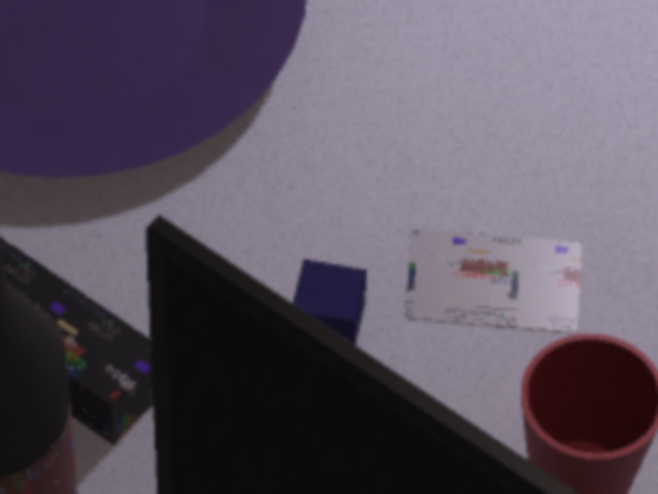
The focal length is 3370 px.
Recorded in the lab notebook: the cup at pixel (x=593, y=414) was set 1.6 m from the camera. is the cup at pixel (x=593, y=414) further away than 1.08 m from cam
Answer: Yes.
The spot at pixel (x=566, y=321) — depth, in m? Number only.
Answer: 1.66
